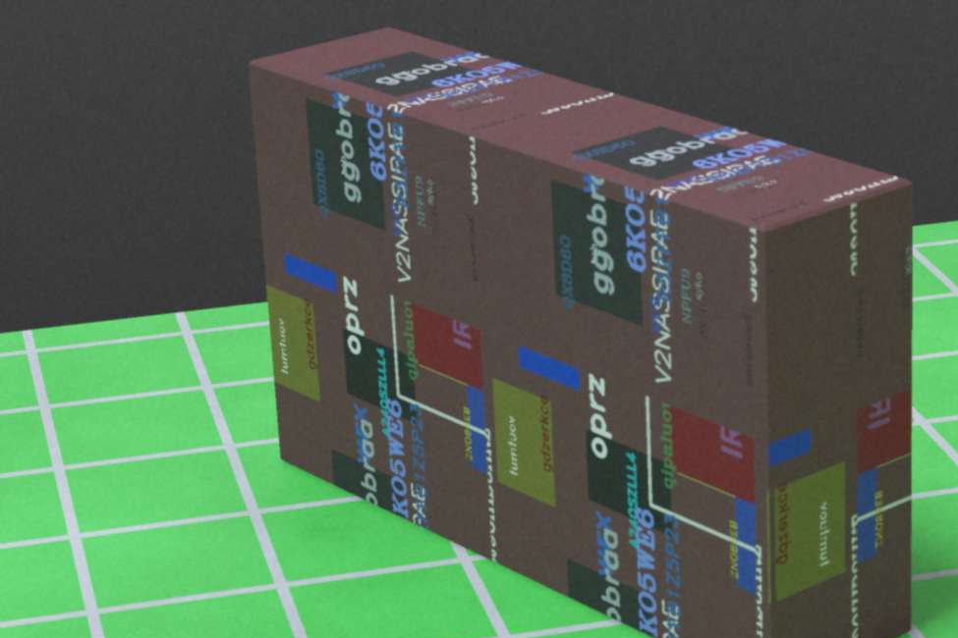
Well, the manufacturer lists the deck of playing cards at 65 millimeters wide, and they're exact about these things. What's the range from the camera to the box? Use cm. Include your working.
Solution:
Physical span ≈ 10.4 cm
Opposite edges: (513, 570), (651, 104)
Span in pixels = √((651 − 513)² + (570 − 104)²) = 486 px
Focal length ≈ 3000 px
Depth = focal length × physical span ÷ span in pixels = 3000 × 10.4 ÷ 486 = 64.2 cm
